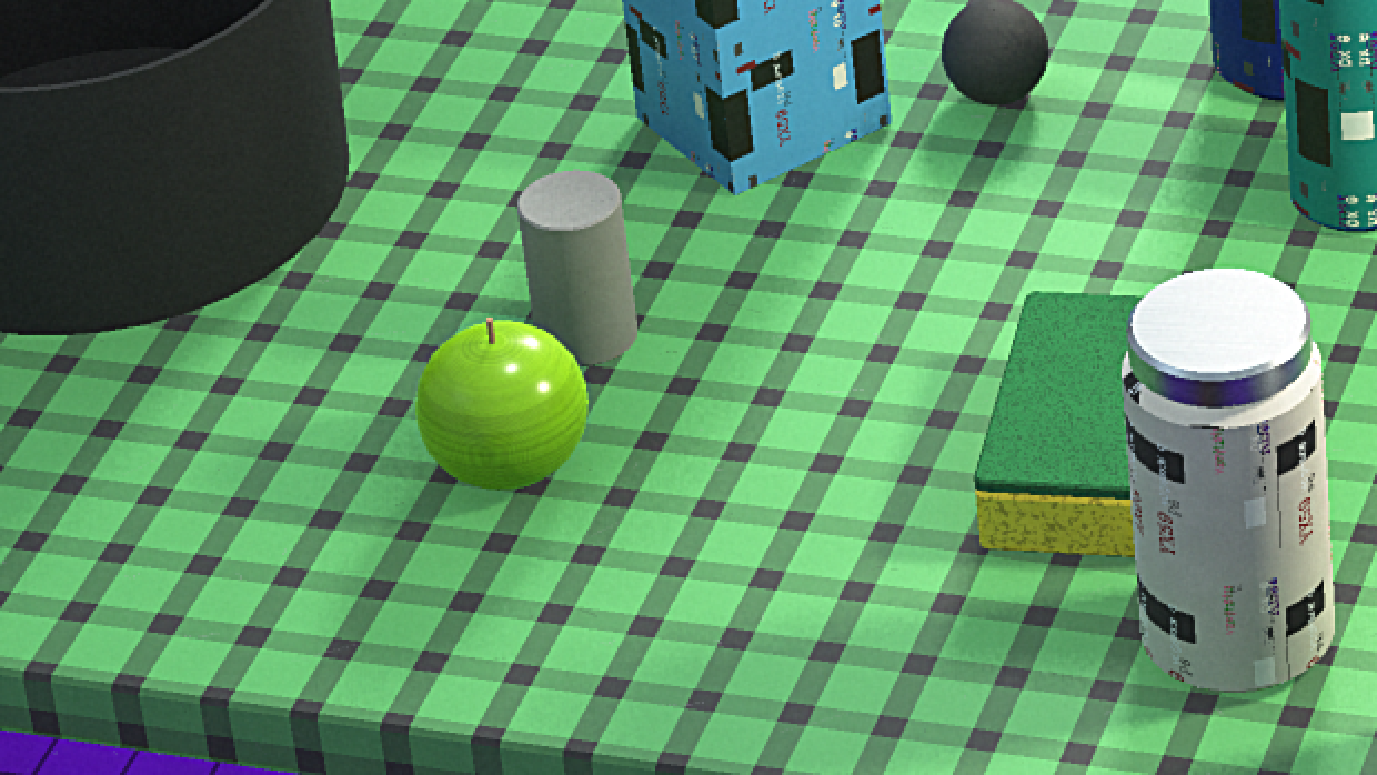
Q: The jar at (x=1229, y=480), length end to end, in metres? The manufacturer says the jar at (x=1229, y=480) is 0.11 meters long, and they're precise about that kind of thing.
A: 0.11 meters
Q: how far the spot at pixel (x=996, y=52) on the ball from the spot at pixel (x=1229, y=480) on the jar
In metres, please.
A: 0.28 meters
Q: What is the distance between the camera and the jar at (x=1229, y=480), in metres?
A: 1.49 meters
